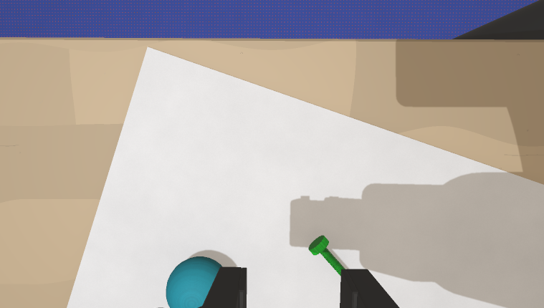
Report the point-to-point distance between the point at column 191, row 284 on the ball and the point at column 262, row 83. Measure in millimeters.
I get 140 mm.
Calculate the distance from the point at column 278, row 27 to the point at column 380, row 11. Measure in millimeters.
The distance is about 285 mm.
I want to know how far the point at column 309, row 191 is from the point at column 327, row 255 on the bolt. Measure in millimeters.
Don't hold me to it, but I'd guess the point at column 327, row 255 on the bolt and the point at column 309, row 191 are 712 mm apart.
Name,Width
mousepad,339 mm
45 mm or so.
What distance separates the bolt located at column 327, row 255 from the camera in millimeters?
It's about 273 mm away.
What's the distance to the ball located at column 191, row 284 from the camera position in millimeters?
The camera is 246 mm from the ball located at column 191, row 284.
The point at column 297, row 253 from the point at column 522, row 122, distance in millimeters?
I get 178 mm.
